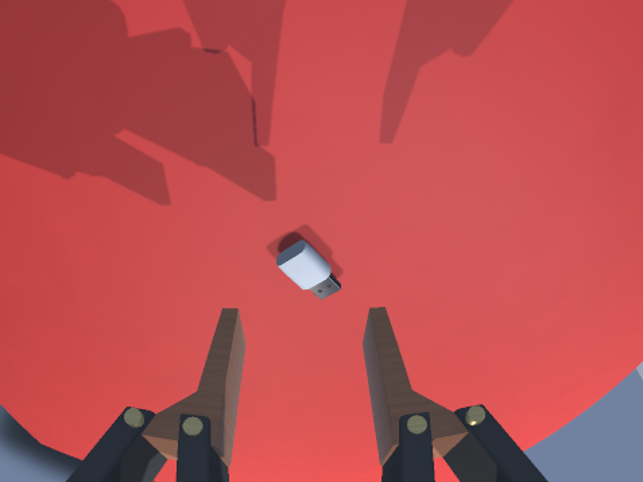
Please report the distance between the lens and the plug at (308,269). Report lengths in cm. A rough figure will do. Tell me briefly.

About 14 centimetres from the camera.

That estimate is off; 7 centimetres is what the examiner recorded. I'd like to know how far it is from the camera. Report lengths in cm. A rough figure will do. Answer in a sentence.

The answer is 7 centimetres.

